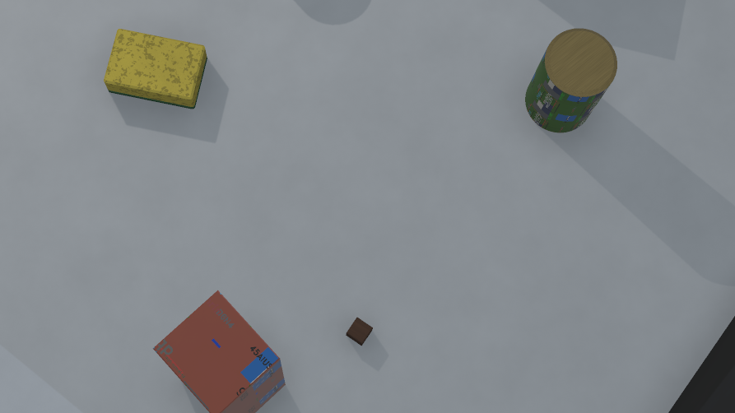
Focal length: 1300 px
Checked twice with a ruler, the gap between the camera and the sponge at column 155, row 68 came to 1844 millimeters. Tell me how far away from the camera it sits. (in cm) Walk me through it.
Distance ≈ 184.4 cm, as given
Answer: 184.4 cm
